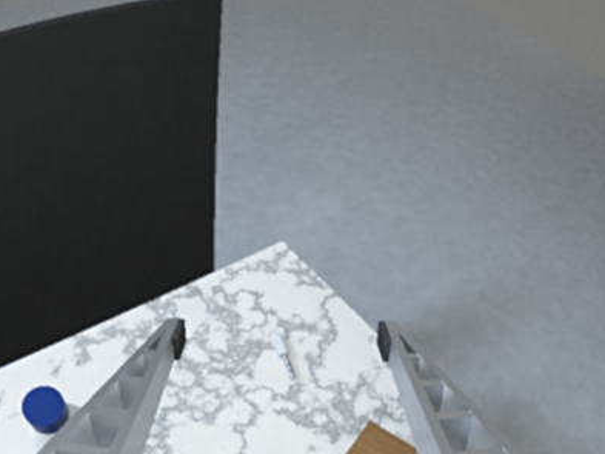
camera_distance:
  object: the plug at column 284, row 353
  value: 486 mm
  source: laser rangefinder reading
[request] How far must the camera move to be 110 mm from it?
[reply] 376 mm
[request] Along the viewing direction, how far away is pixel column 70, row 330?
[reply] 718 mm
